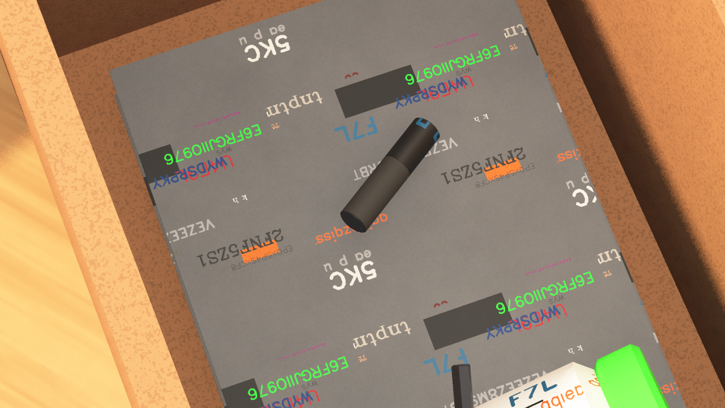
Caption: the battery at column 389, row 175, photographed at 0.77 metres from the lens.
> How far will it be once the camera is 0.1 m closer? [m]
0.67
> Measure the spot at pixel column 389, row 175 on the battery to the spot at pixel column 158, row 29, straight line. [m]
0.112
